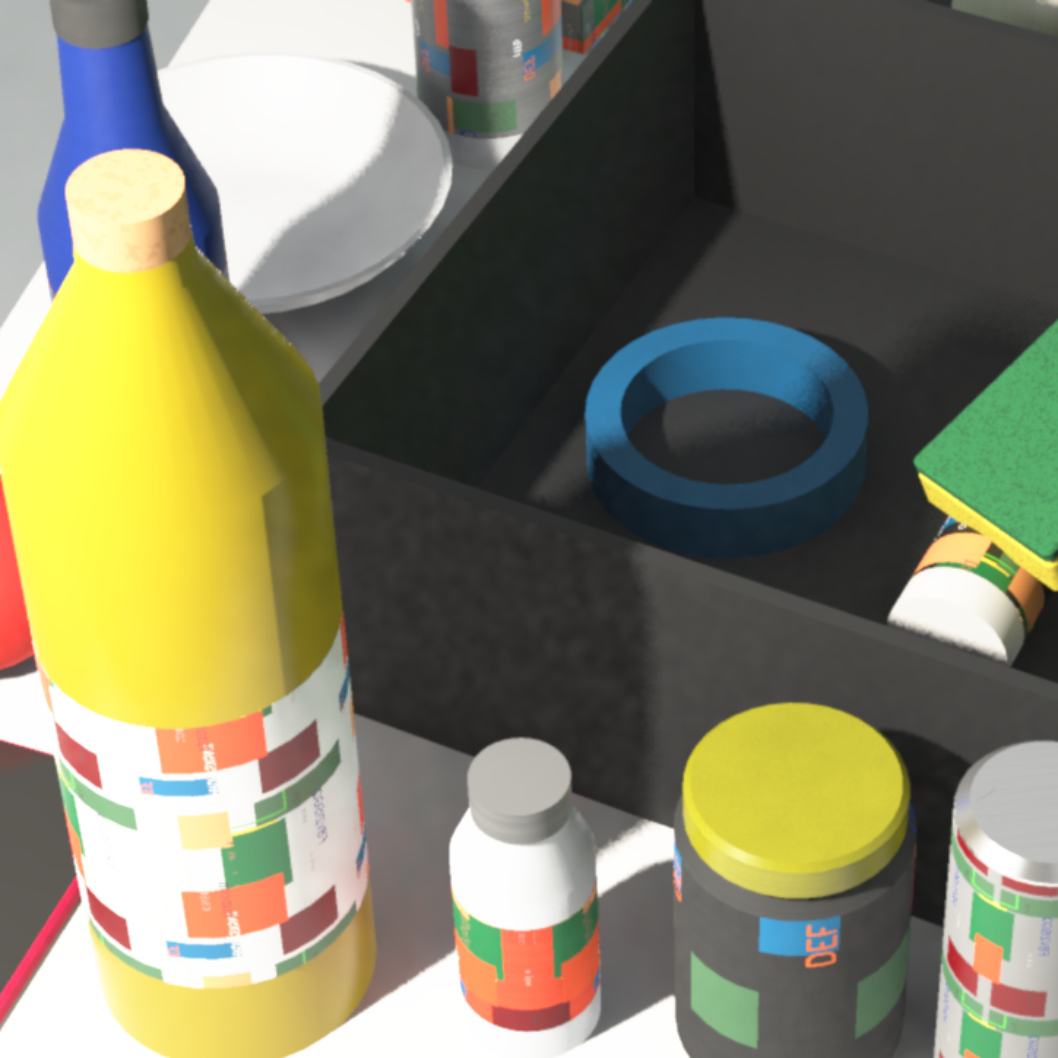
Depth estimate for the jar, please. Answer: Seen from the camera, the jar lies at a depth of 100 centimeters.
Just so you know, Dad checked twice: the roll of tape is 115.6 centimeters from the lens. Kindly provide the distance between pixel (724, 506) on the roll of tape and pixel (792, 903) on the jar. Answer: The segment joining pixel (724, 506) on the roll of tape and pixel (792, 903) on the jar has a length of 23.4 centimeters.
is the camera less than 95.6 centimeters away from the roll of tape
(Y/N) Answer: N.
